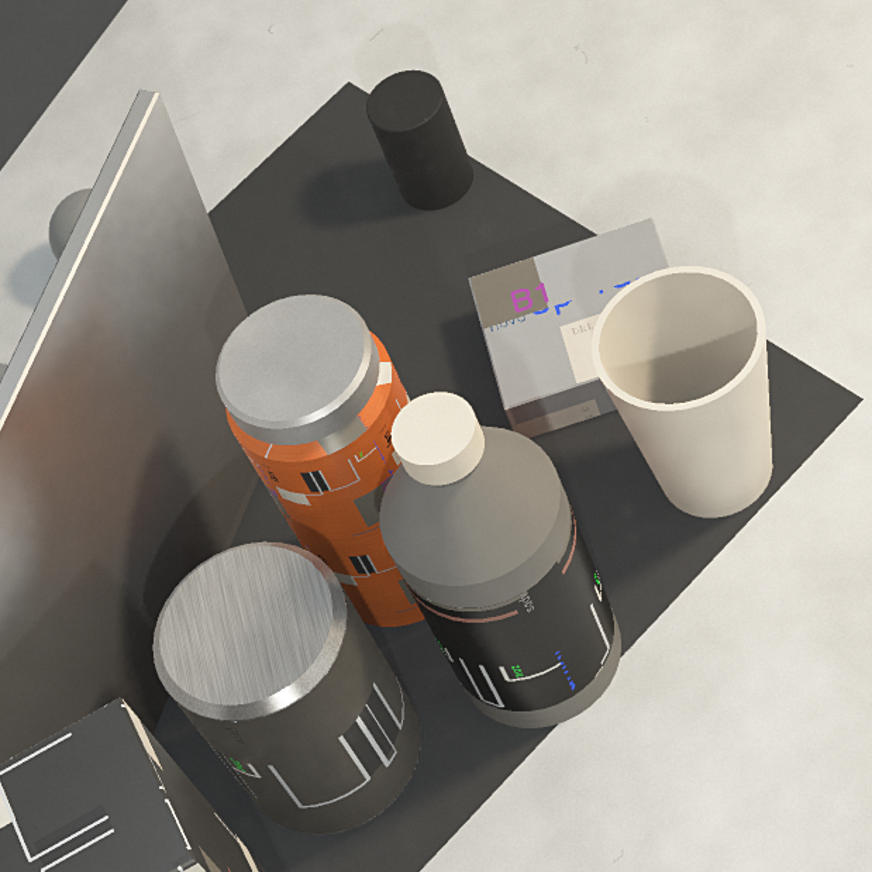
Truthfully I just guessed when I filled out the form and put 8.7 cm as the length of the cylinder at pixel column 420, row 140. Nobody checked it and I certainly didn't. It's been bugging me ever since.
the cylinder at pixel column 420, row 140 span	6.4 cm
